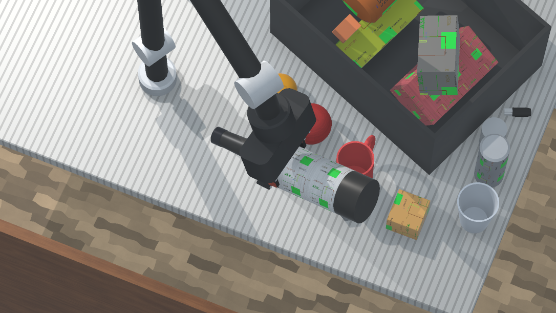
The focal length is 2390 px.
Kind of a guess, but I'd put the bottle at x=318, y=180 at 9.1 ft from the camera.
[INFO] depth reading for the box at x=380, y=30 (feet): 14
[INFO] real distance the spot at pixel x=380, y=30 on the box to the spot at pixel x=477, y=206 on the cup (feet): 1.2
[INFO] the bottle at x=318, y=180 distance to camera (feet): 12.6
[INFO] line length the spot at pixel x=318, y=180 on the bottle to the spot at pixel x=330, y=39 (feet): 1.9
